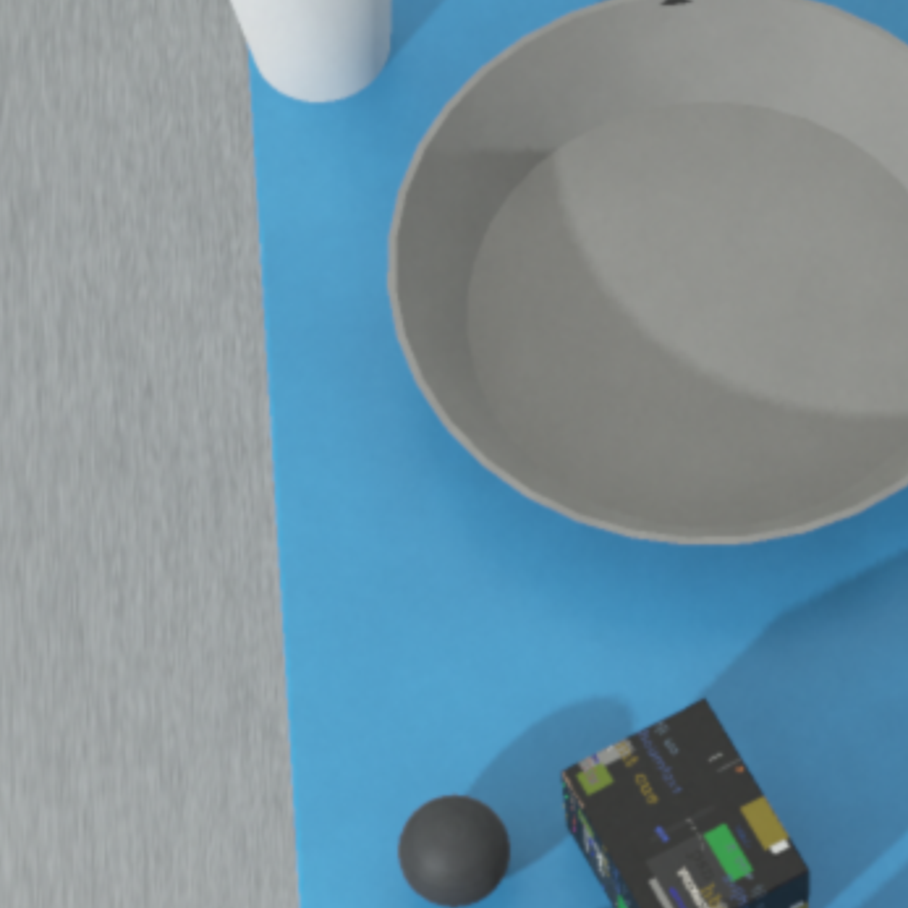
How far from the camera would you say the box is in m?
I'd say 1.37 m.
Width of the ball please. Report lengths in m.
About 0.04 m.
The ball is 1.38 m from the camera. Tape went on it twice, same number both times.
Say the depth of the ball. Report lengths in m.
The camera is 1.38 m from the ball.
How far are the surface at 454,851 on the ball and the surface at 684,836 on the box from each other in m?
0.08 m
